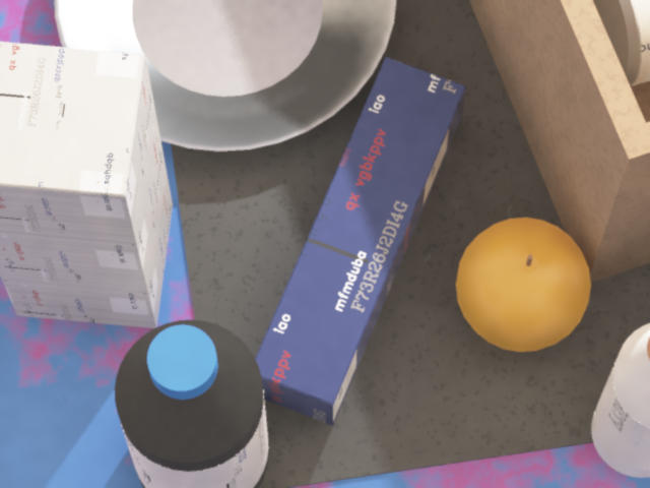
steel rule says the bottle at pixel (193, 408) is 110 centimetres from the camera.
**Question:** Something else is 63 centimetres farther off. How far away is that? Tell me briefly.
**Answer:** Going by the figure you gave, it's 173 centimetres.

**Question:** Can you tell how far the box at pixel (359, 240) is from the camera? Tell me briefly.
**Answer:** That's 125.4 centimetres.

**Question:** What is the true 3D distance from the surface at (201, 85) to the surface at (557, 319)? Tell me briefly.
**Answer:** 26.6 centimetres

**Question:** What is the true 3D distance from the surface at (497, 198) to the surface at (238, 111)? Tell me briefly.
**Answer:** I get 16.3 centimetres.

